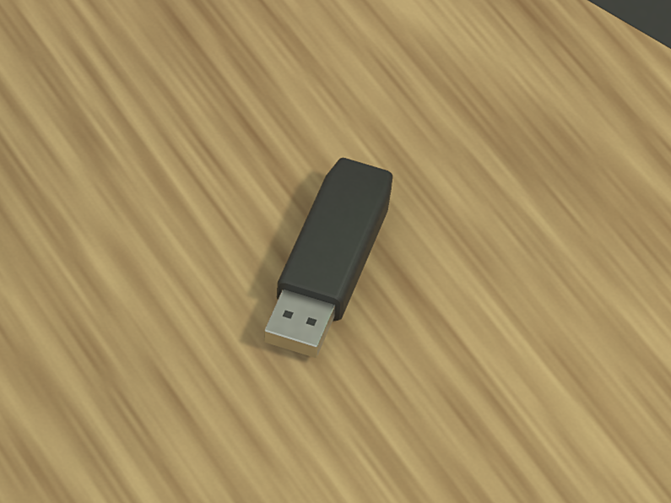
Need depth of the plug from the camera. 0.544 meters or so.
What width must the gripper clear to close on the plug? 0.016 meters or so.
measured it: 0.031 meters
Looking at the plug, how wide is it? 0.031 meters
